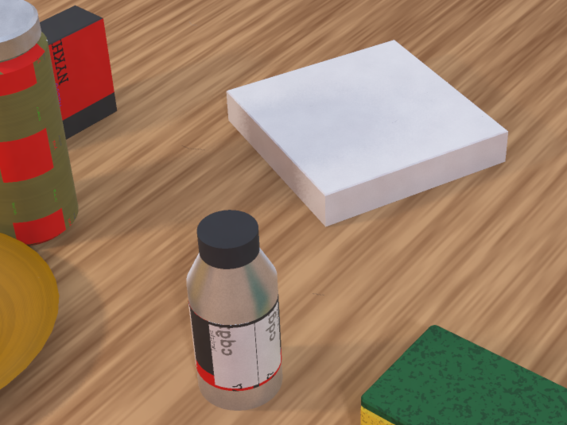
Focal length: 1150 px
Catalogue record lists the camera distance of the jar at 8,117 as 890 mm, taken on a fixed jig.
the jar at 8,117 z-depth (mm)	890
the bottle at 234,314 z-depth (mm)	764
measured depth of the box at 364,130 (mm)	1034
